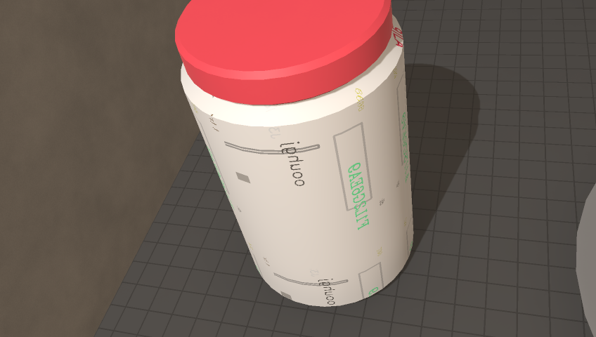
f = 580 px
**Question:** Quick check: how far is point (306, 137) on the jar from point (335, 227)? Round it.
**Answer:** 5 cm

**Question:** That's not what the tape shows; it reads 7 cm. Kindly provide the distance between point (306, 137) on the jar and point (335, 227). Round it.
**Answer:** 7 cm

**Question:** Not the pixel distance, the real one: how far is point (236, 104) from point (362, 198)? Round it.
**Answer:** 9 cm

